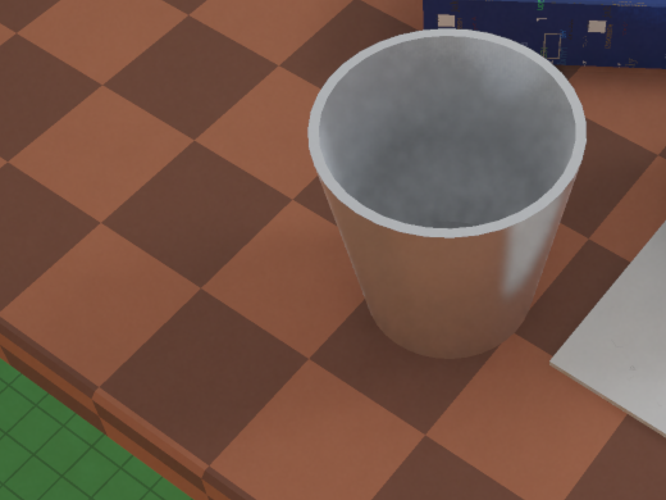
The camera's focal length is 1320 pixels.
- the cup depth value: 42.5 centimeters
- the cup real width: 7.3 centimeters
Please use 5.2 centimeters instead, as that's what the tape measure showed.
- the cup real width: 5.2 centimeters
